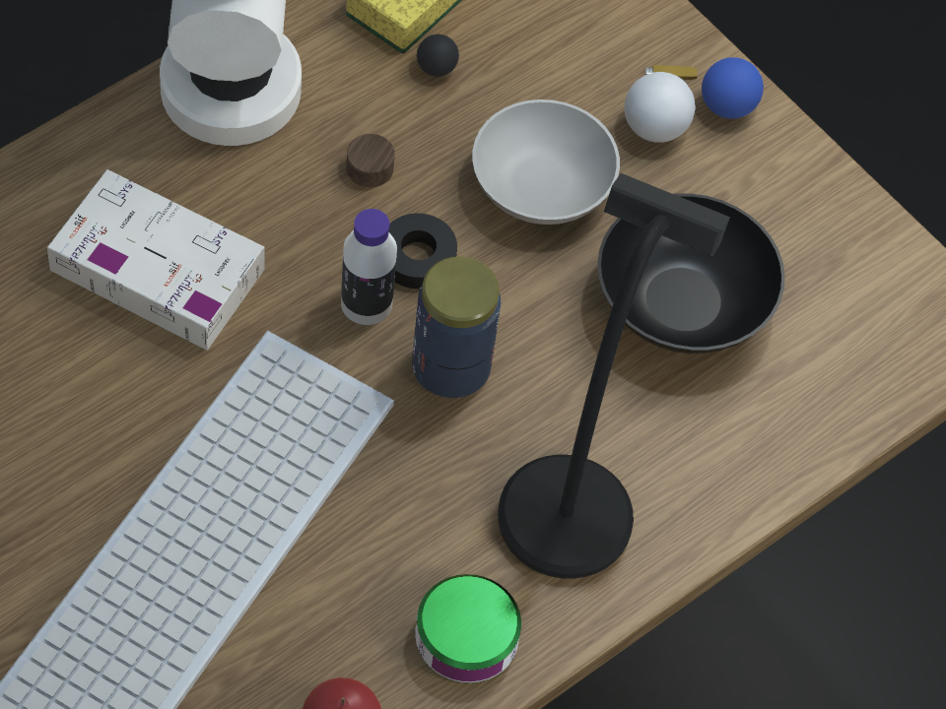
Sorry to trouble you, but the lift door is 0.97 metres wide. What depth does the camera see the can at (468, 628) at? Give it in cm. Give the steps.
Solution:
True span ≈ 8.3 cm
Edge pixels: (417, 618), (519, 638)
Span in pixels = √((519 - 417)² + (638 - 618)²) = 104 px
Focal length ≈ 2490 px
Distance from the camera = focal length · true span / span in pixels = 2490 · 8.3 / 104 = 198.7 cm
